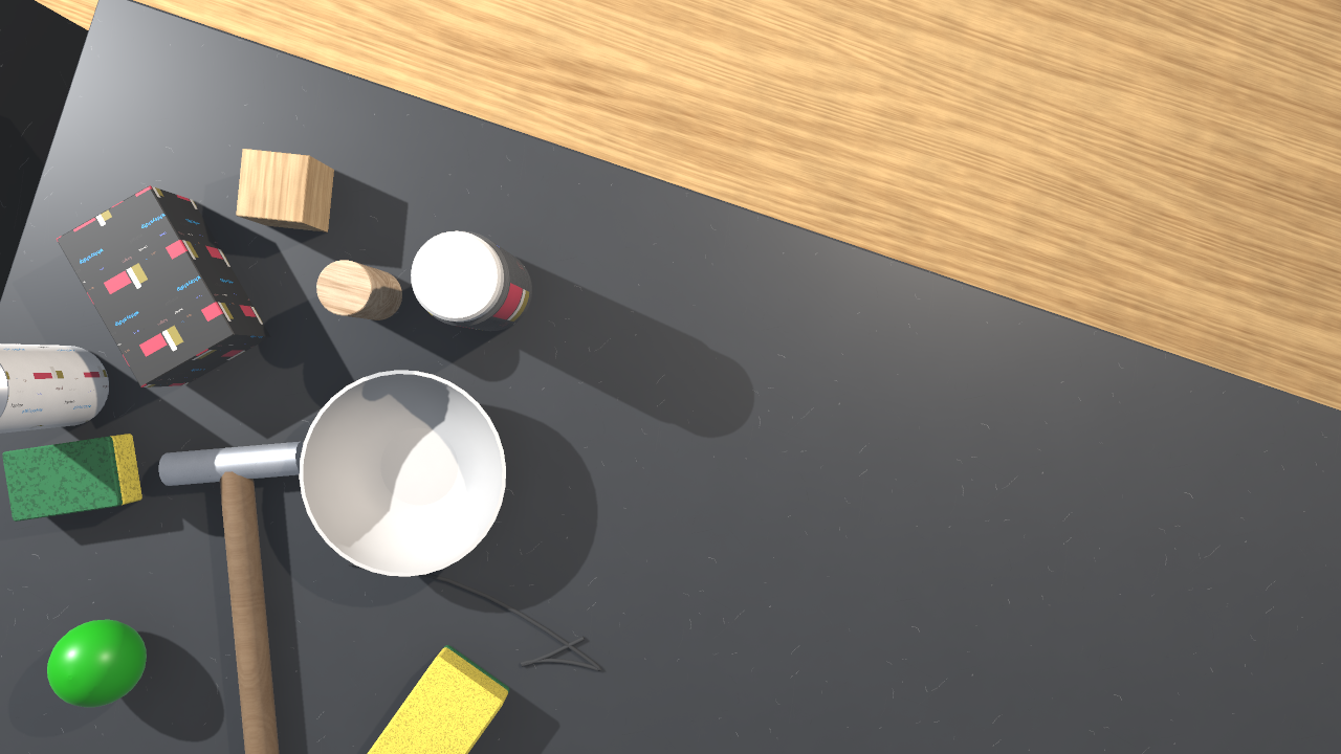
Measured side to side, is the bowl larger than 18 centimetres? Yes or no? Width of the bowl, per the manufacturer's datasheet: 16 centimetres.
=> No.
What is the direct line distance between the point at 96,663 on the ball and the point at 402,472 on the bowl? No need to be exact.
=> Around 27 centimetres.
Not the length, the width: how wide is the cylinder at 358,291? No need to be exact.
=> Around 4 centimetres.
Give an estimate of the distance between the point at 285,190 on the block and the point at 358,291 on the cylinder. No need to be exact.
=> Around 11 centimetres.
